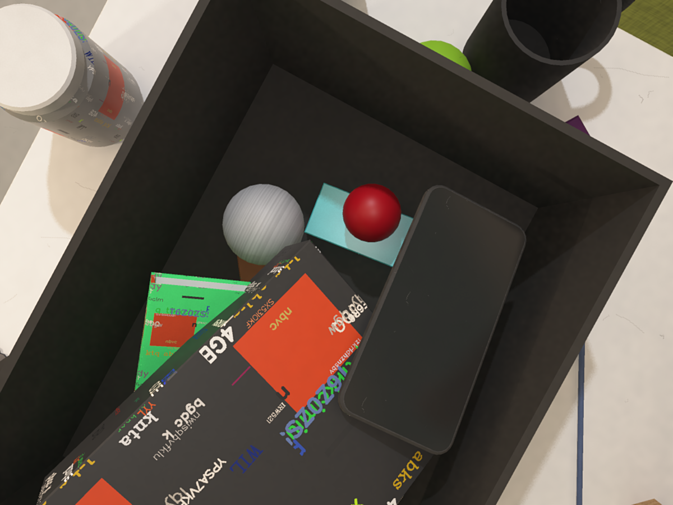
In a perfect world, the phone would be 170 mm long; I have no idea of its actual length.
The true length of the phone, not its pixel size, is 144 mm.
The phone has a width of 71 mm.
